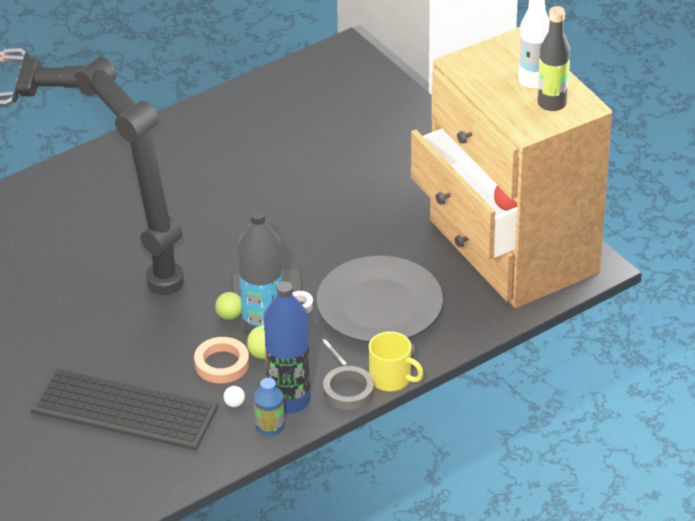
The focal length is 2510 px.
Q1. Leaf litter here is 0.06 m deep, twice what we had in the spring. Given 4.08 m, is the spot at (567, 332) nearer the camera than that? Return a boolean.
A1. false

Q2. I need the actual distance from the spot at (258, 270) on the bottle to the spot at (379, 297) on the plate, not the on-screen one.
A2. 0.34 m

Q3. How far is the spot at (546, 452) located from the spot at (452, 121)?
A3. 1.13 m

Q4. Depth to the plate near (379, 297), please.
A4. 5.34 m

